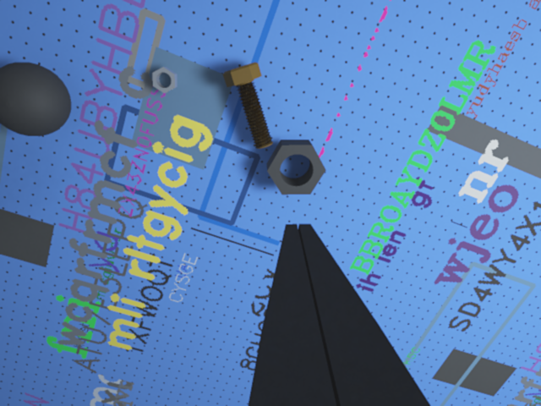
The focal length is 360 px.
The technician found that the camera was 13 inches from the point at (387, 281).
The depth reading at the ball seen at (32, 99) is 8.6 inches.
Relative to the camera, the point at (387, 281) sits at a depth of 13 inches.
